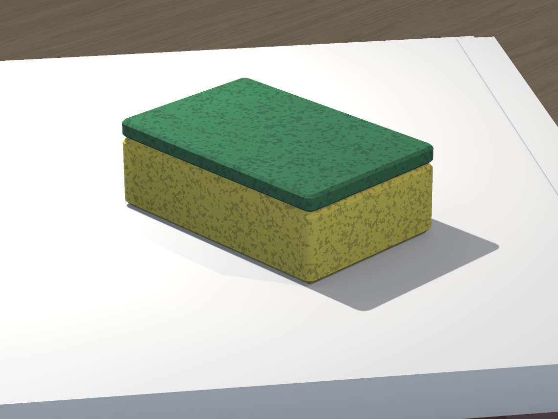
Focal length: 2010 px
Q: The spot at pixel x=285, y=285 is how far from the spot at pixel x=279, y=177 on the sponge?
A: around 1.4 in
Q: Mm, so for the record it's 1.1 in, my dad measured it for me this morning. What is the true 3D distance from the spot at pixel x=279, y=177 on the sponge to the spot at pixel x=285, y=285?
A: 1.1 in
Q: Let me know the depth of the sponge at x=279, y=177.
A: around 20.5 in
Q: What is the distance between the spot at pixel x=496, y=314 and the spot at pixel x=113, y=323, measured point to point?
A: around 3.8 in
